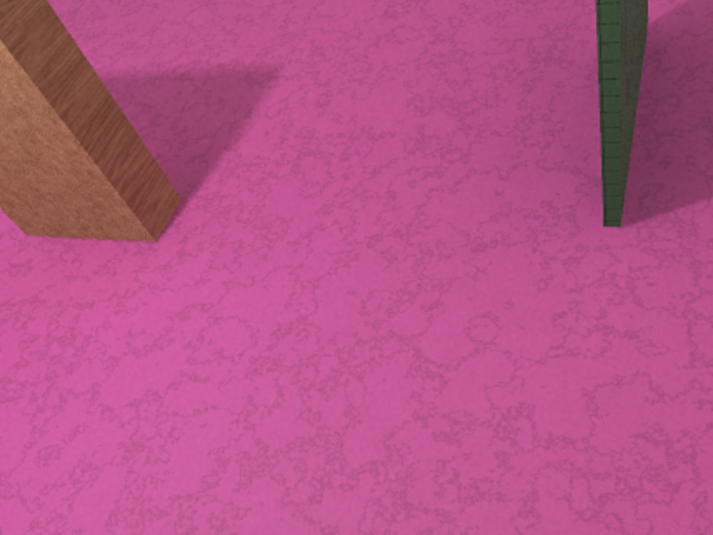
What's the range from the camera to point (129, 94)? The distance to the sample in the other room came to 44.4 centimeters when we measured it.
222.8 centimeters
